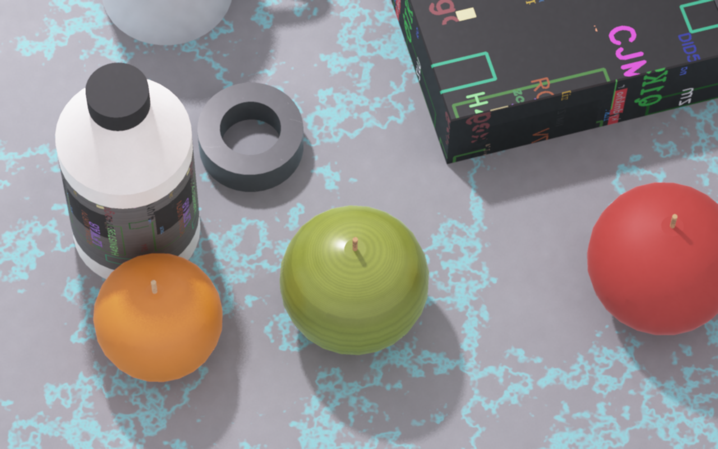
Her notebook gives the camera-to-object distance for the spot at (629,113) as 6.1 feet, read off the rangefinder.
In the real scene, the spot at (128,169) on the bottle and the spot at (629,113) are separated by 1.3 feet, point to point.
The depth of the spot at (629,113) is 6.1 feet.
